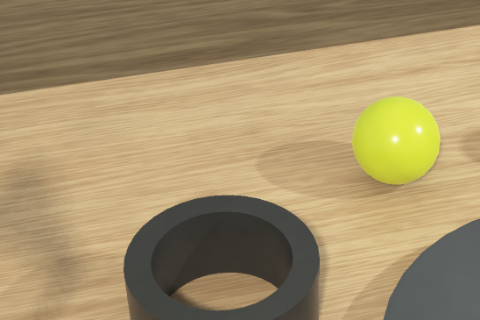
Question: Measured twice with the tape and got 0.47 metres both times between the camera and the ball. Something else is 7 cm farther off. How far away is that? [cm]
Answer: 54 cm

